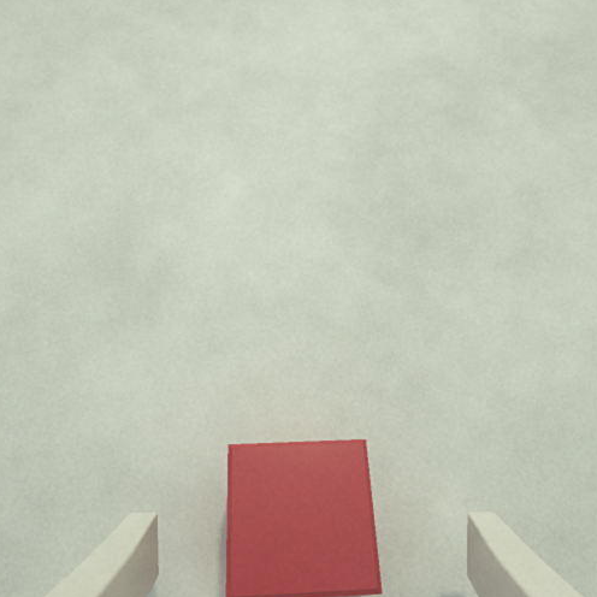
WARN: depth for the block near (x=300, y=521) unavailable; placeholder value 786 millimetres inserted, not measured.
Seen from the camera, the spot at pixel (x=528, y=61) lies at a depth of 242 millimetres.
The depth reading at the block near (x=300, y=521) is 117 millimetres.
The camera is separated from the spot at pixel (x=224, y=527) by 145 millimetres.
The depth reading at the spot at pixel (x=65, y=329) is 171 millimetres.
